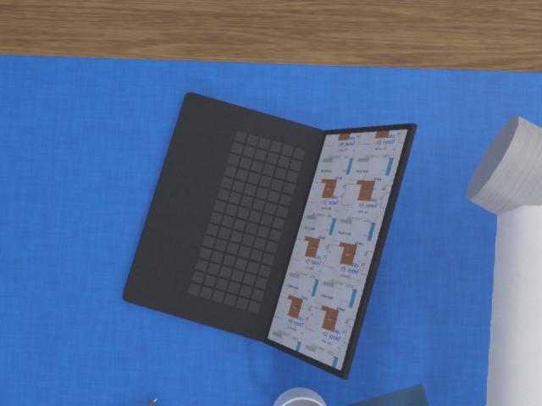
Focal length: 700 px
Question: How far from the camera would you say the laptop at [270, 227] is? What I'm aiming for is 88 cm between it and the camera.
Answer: approximately 108.2 cm

